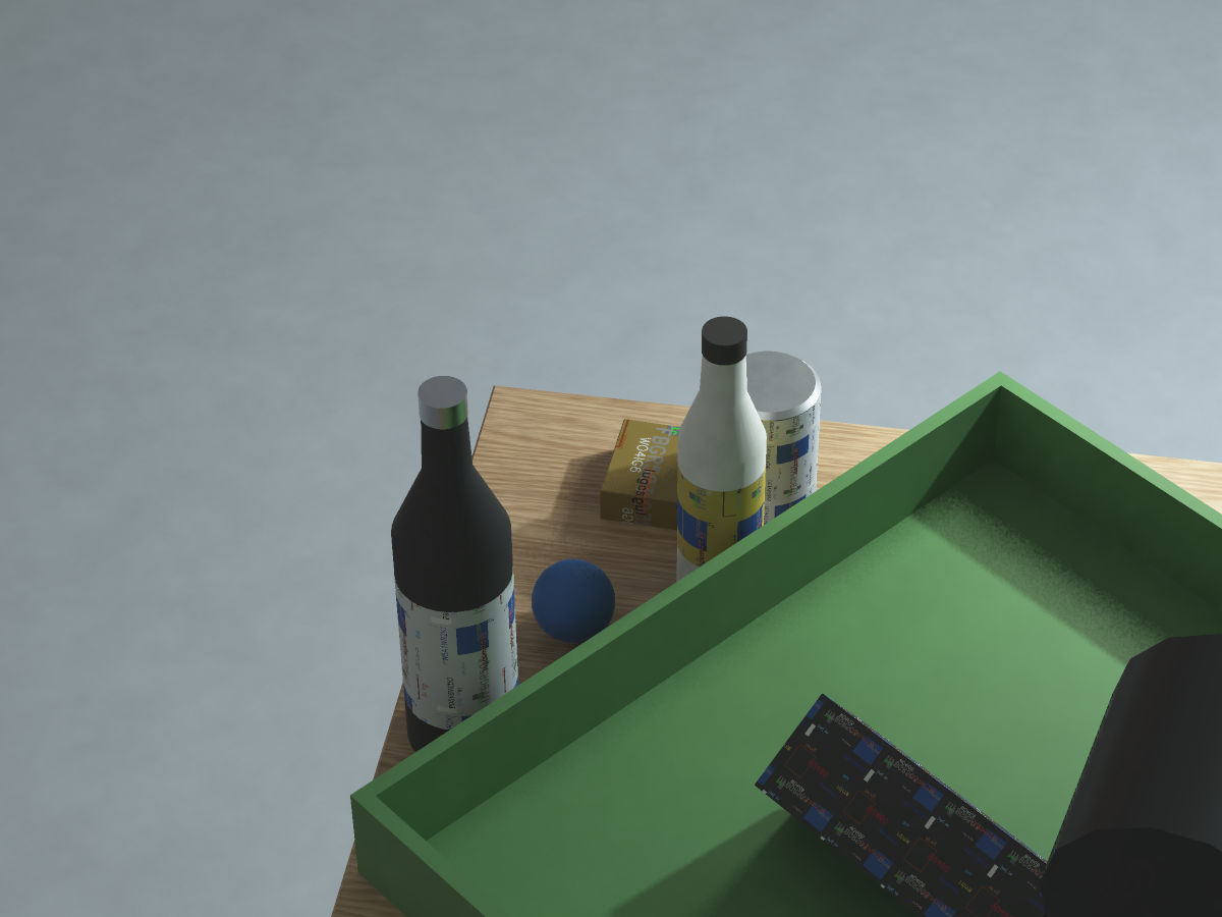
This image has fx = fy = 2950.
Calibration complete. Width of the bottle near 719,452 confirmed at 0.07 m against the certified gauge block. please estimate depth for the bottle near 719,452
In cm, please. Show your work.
Real size: about 7.0 cm (given)
Opposite edges: (679, 448), (765, 450)
Size in pixels = sqrt((765 - 679)^2 + (450 - 448)^2) = 86 px
Depth = focal length * real size / size in pixels = 2950 * 7.0 / 86 = 240.1 cm
